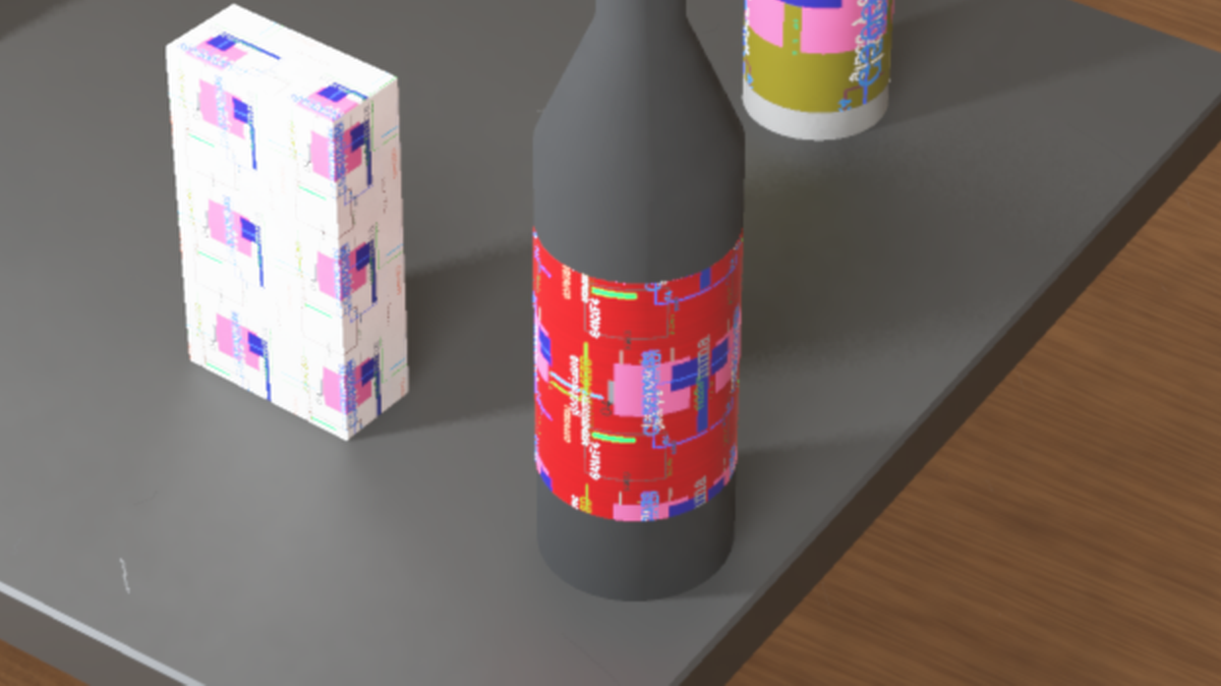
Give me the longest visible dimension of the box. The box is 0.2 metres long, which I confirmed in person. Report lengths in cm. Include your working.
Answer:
Real size = 20.0 cm (your figure)
There's nothing to calculate: the length is 20.0 cm.
